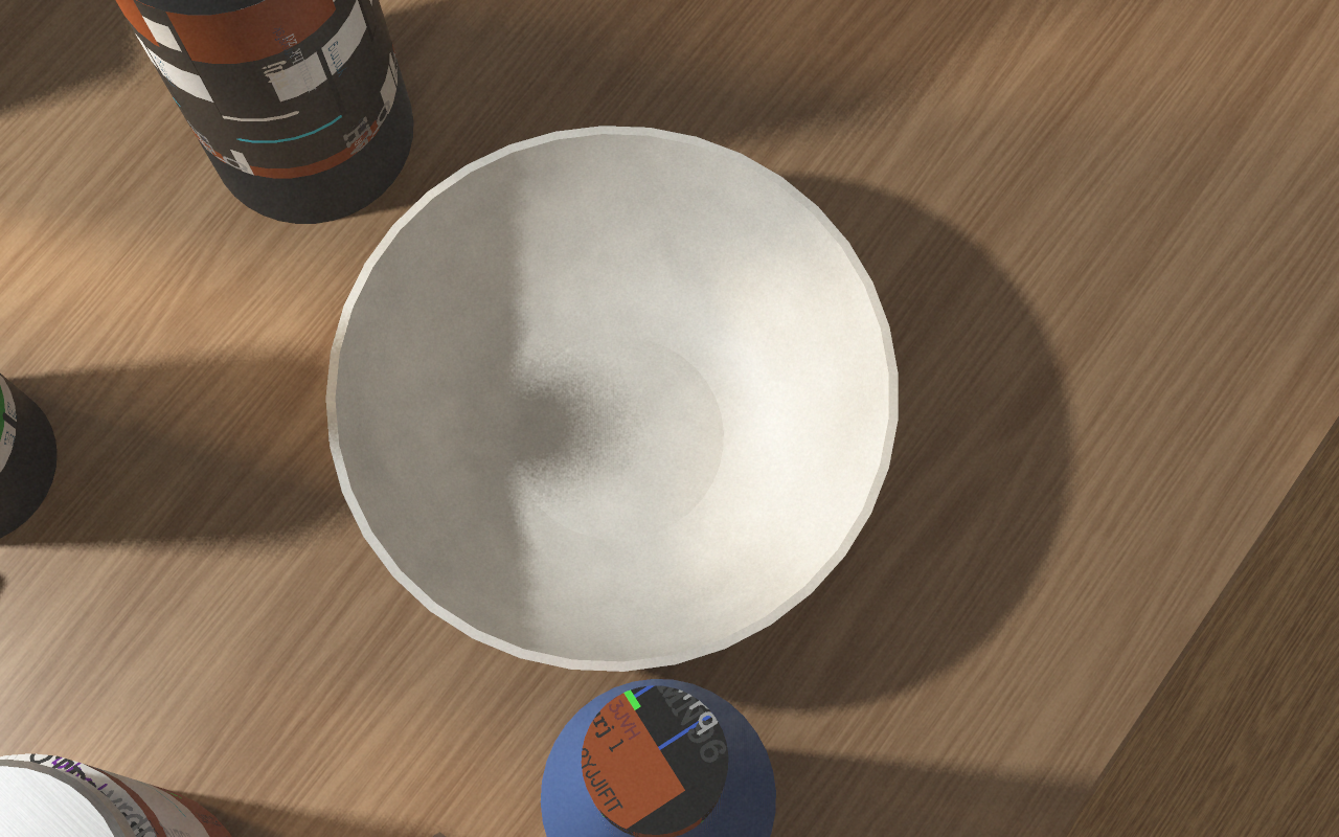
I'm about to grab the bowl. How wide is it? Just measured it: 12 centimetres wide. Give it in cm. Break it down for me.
True size ≈ 12.0 cm (as stated)
No estimate is needed, so the answer is 12.0 cm.
